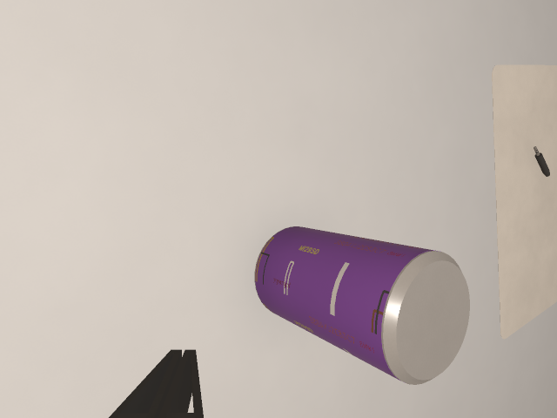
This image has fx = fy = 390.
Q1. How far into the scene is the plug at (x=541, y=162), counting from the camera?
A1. Looks like 0.487m.

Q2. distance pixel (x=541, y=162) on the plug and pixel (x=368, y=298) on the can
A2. Around 0.428m, point to point.

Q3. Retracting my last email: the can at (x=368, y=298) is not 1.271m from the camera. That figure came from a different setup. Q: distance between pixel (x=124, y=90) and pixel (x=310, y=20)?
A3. The distance is about 0.146m.

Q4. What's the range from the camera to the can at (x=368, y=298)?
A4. 0.184m, roughly.

